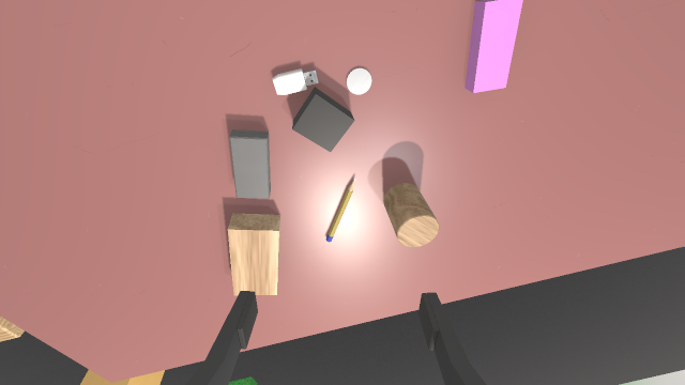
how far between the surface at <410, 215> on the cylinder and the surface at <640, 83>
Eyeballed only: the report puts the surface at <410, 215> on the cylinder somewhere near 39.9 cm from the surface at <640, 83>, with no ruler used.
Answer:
Close to 29.8 cm.
